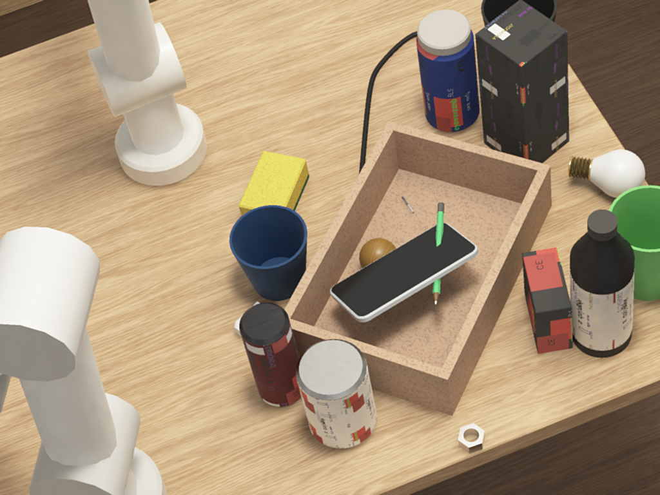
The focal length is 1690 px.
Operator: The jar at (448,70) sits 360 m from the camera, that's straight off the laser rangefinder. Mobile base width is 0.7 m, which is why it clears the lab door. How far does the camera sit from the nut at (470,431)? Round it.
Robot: ~1.8 m.
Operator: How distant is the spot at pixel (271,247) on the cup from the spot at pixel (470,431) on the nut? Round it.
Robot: ~0.3 m.
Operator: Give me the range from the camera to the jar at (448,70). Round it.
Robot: Roughly 2 m. The 360 m figure must have the wrong number or unit.
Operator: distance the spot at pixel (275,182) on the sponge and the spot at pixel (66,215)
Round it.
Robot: ~0.3 m.
